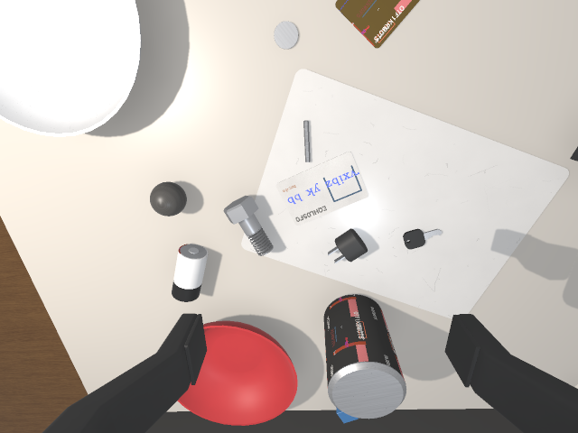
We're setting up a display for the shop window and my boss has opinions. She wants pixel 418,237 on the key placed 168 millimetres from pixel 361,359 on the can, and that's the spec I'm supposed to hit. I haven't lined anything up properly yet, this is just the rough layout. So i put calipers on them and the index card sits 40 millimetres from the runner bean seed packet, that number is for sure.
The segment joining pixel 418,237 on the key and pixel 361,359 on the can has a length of 144 millimetres.
